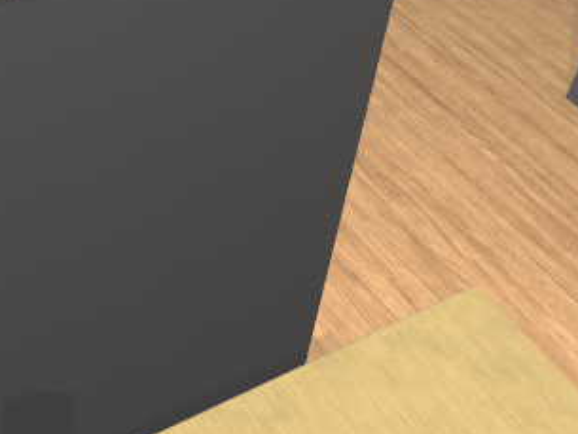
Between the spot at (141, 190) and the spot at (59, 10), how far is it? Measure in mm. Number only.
191
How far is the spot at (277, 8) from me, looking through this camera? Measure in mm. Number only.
645
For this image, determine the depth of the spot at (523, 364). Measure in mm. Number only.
648
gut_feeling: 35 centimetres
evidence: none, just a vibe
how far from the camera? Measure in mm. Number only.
648
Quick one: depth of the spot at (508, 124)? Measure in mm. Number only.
2391
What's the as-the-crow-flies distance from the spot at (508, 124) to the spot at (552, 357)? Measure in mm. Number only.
912
